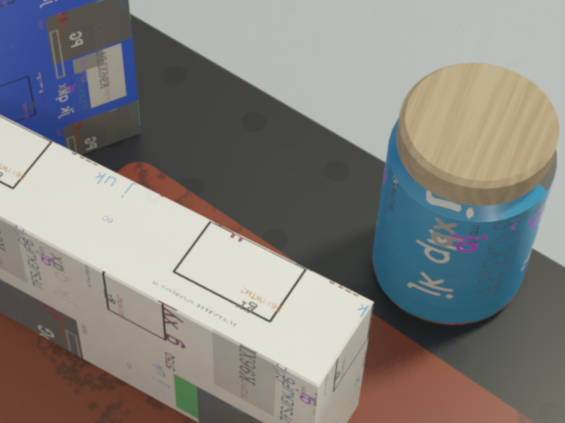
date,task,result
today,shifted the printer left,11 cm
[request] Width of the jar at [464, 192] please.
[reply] around 6.1 cm
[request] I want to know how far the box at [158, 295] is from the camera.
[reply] around 53.2 cm
